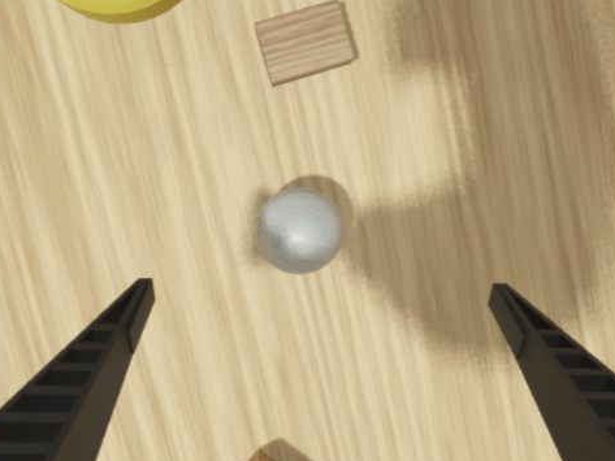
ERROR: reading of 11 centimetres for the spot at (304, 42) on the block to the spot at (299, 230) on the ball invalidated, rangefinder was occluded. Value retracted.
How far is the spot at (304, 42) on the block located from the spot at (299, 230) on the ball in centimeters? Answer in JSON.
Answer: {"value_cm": 9.2}
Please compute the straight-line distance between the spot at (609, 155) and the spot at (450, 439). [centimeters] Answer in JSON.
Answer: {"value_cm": 18.2}
